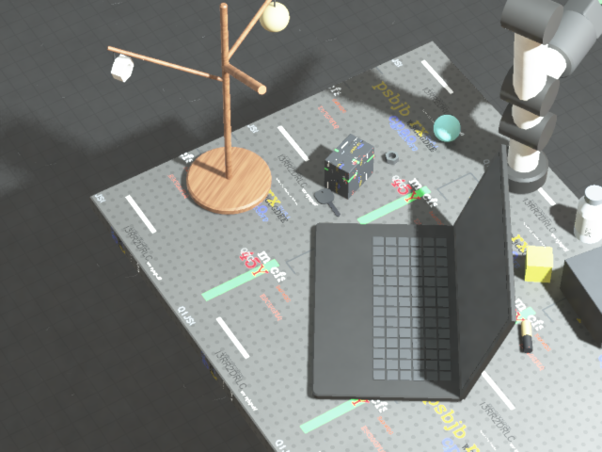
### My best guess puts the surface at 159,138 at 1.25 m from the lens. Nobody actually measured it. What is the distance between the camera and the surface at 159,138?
around 4.36 m

